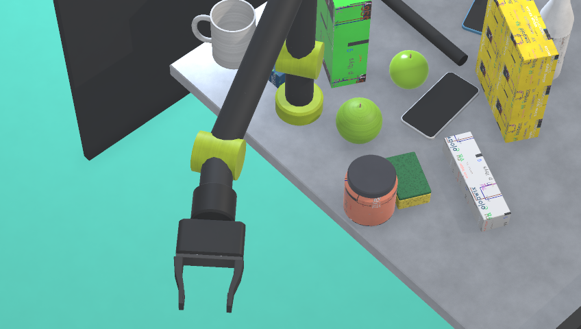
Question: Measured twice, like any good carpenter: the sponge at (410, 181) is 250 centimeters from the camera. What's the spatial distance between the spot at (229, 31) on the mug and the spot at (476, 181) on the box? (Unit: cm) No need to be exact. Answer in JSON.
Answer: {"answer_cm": 57}

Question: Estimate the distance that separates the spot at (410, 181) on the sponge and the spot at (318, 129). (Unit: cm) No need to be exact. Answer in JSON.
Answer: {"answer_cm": 23}

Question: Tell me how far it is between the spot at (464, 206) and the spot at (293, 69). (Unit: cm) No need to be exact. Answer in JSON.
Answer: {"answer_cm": 42}

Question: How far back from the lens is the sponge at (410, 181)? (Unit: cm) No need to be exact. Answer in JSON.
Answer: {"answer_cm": 250}

